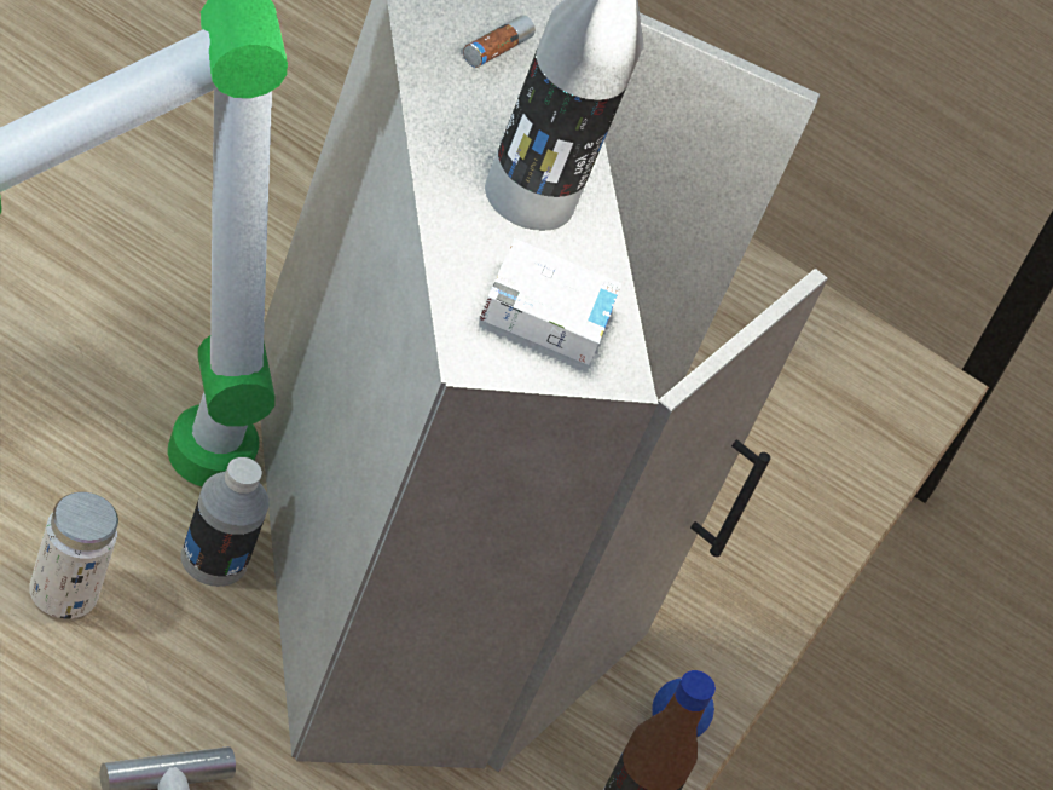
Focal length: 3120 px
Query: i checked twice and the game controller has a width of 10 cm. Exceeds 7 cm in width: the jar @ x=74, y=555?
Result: no
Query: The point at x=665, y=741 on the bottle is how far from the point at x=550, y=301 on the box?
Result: 44 cm
